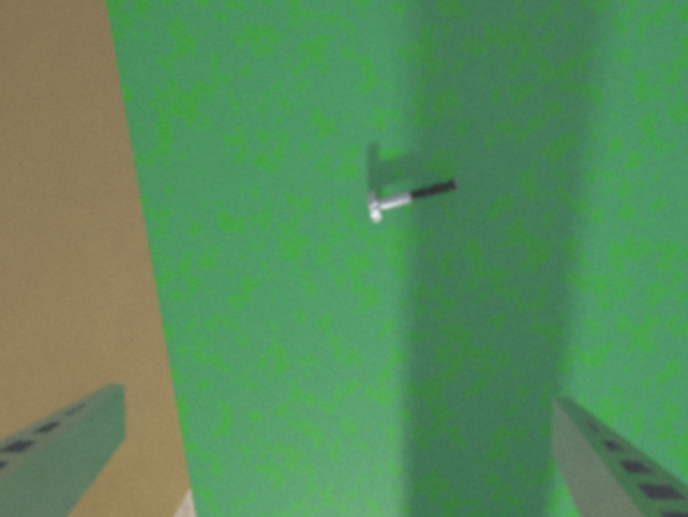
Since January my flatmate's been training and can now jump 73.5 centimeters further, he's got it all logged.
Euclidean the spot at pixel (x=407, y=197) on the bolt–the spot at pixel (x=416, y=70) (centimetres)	6.1
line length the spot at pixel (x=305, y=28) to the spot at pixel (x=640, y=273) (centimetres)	20.2
